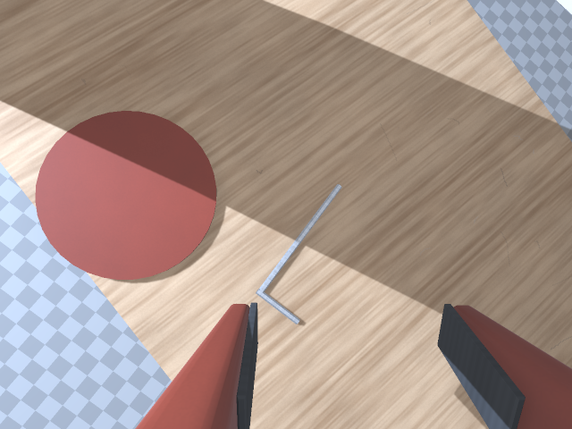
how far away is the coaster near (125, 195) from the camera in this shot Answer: Roughly 7.7 inches
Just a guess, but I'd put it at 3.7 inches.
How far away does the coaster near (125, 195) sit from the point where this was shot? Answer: Roughly 7.7 inches
